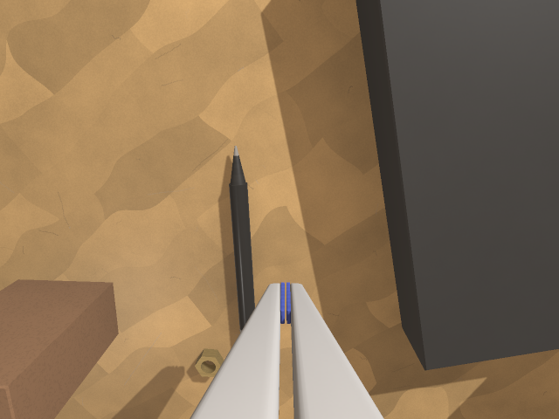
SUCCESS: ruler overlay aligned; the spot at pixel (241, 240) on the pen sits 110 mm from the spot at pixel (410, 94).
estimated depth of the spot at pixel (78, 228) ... 207 mm
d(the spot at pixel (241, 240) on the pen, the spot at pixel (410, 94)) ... 110 mm
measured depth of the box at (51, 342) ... 159 mm
